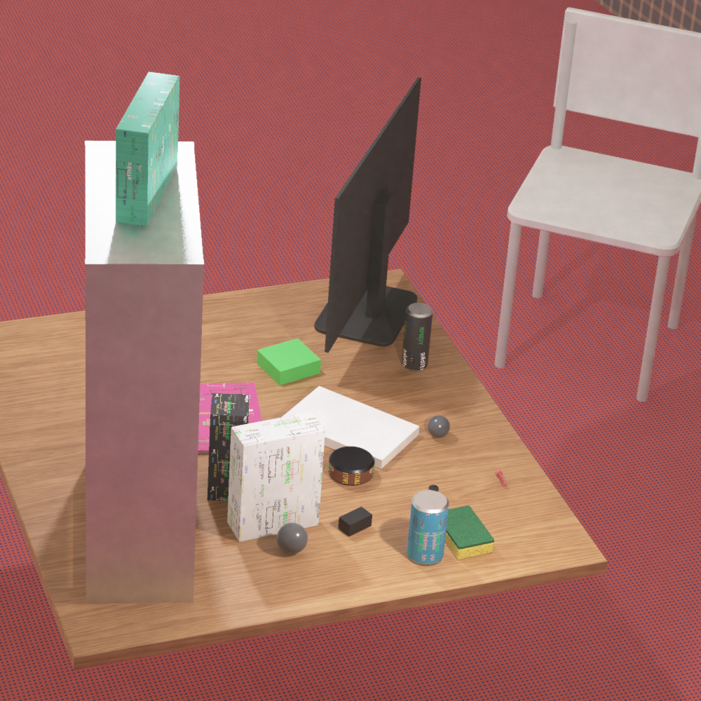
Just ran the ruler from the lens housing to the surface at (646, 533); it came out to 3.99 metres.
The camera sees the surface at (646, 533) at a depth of 3.99 metres.
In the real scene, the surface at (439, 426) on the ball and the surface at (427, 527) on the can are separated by 0.29 metres, point to point.
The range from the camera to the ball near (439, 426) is 3.23 metres.
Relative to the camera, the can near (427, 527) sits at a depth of 2.96 metres.
